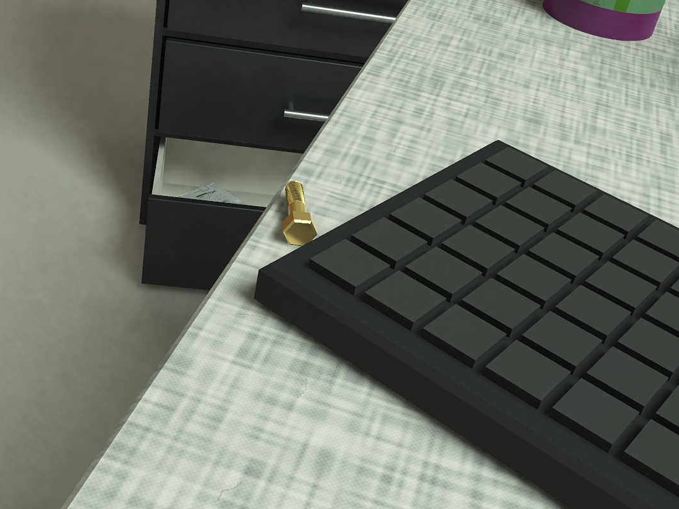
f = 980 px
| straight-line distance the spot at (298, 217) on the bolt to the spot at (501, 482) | 10.4cm |
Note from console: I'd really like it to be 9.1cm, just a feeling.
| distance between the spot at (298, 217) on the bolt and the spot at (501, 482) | 10.4cm |
